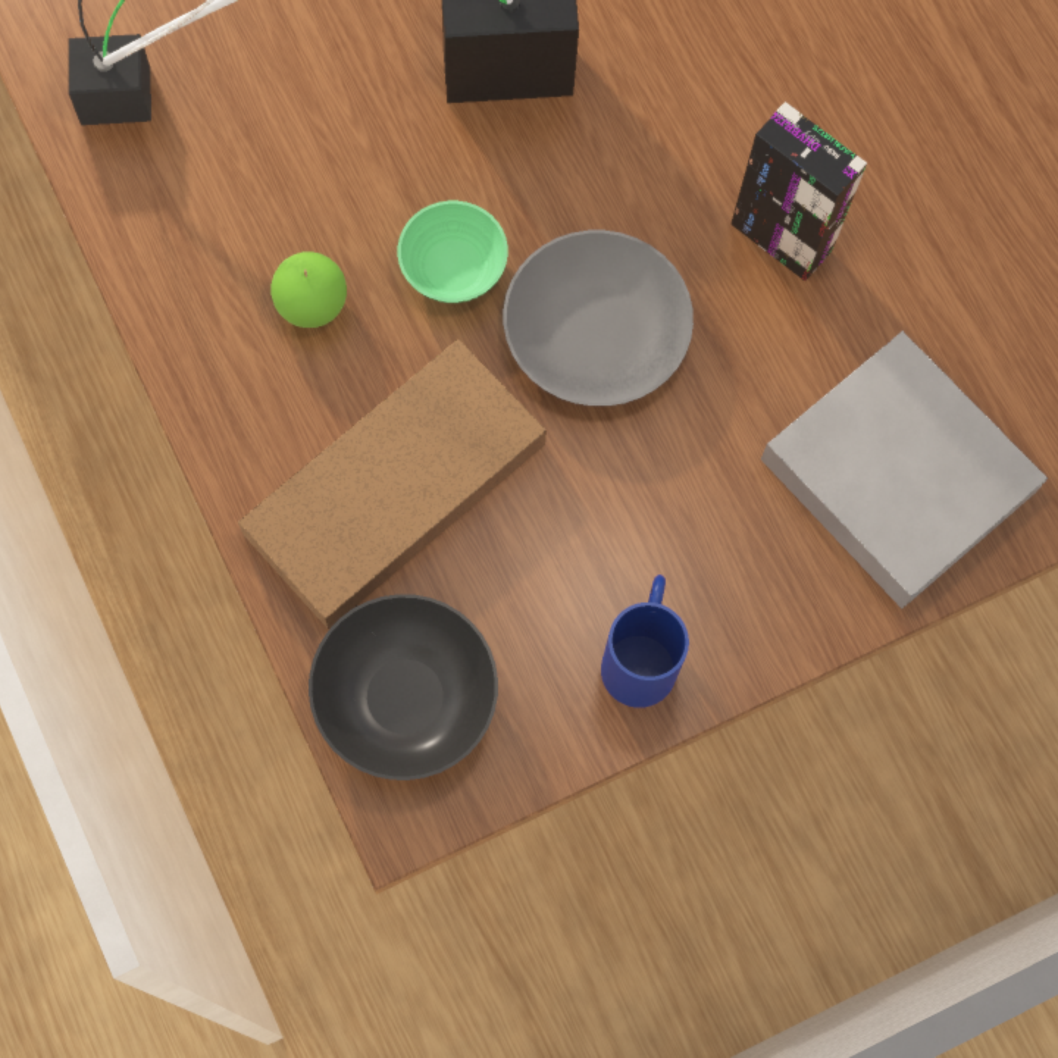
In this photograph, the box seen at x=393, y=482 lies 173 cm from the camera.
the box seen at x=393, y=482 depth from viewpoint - 173 cm.
